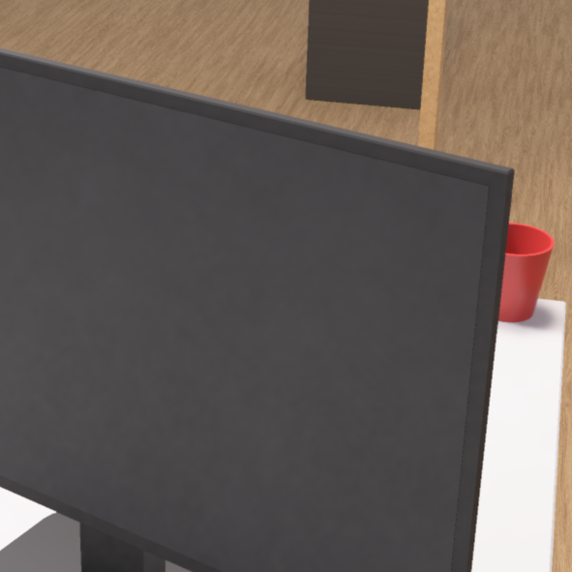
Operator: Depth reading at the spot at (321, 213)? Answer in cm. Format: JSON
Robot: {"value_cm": 78.1}
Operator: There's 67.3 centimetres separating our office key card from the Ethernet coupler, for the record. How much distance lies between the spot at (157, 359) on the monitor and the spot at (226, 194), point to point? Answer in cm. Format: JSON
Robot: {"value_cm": 13.1}
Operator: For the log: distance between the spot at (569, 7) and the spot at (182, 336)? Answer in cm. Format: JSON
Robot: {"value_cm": 465.1}
